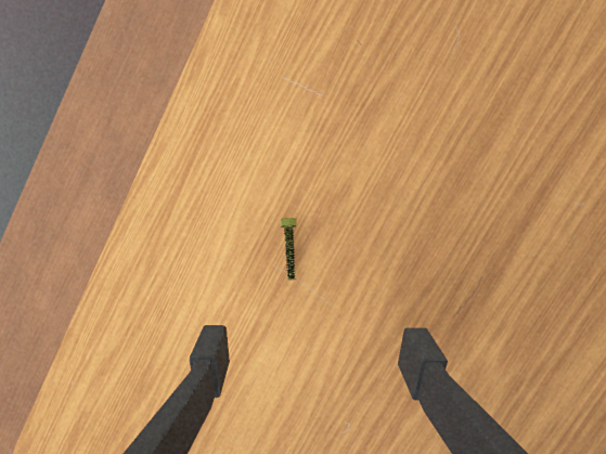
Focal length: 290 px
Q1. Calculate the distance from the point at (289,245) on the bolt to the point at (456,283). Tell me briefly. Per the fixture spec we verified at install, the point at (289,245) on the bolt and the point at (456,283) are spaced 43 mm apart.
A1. Straight line: 43 mm.

